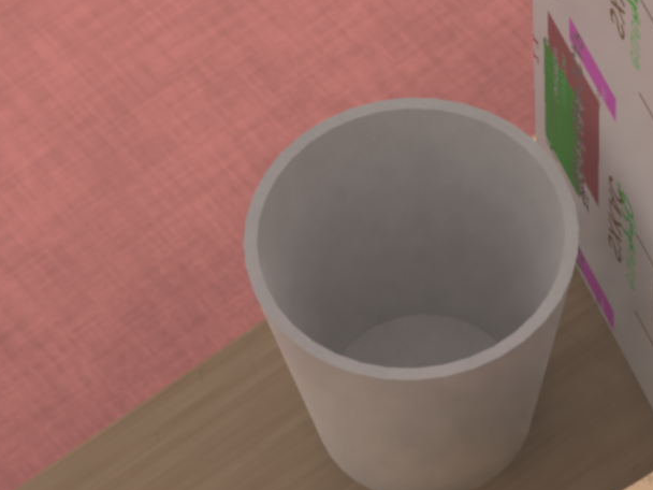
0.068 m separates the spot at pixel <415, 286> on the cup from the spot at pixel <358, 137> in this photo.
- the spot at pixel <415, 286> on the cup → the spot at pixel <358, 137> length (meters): 0.068
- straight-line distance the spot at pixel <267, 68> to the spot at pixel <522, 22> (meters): 0.178
